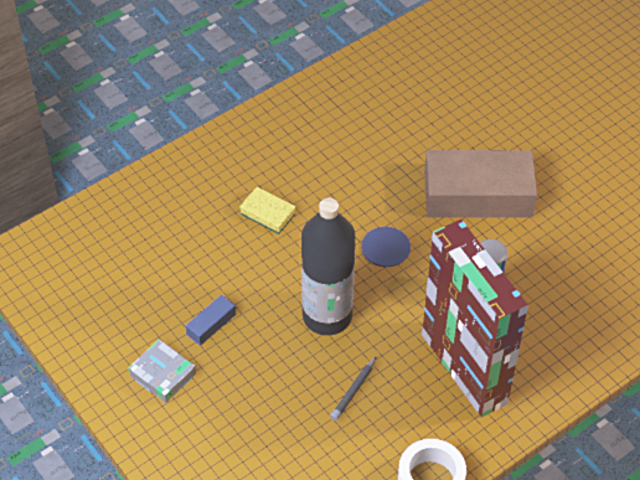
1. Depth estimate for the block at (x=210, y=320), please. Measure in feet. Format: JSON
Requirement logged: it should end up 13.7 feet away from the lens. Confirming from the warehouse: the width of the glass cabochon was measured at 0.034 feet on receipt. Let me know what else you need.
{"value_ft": 8.4}
